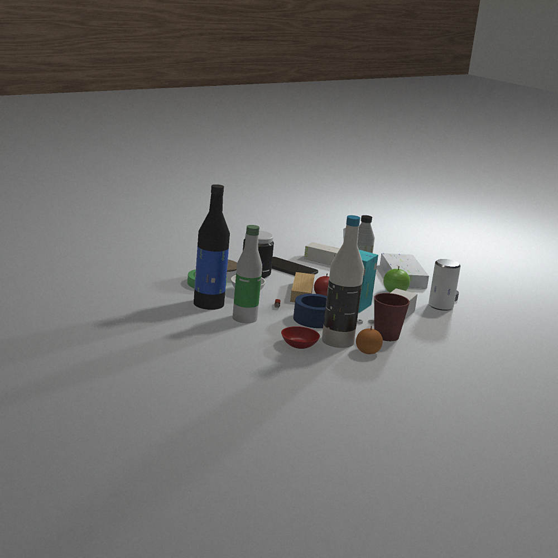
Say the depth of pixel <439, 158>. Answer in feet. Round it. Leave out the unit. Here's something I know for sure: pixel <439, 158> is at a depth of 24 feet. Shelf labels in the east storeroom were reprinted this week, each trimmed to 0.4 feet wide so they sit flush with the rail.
24

